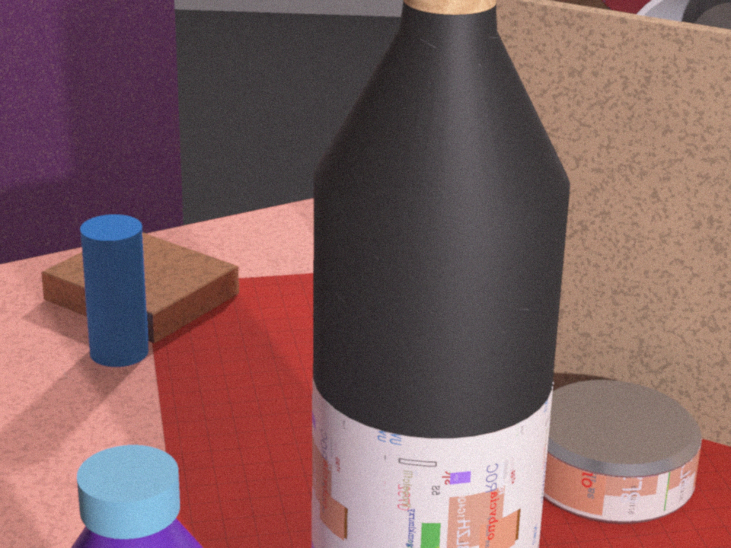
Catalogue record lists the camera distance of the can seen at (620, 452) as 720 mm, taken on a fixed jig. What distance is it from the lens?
720 mm
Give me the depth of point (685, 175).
740 mm
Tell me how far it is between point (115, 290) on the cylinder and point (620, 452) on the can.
292 mm
